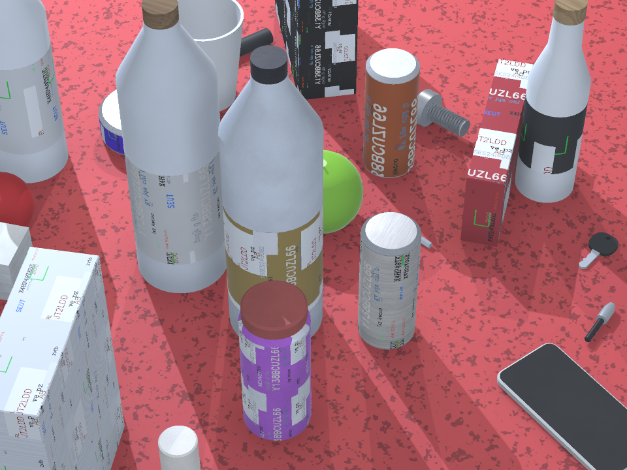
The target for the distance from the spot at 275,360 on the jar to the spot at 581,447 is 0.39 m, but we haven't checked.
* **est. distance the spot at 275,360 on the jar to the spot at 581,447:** 0.28 m.
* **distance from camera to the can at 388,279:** 1.34 m.
